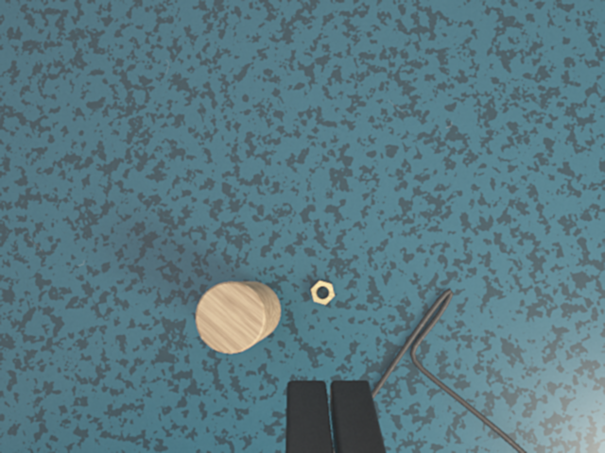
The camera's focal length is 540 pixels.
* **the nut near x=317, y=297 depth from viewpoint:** 41.5 centimeters.
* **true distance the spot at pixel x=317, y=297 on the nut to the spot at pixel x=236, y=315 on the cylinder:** 8.6 centimeters.
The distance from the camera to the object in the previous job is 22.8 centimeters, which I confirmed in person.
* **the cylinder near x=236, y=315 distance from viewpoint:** 34.7 centimeters.
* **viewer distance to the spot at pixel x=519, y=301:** 41 centimeters.
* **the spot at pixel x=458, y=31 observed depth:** 43.5 centimeters.
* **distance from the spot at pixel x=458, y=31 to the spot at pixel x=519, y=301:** 21.8 centimeters.
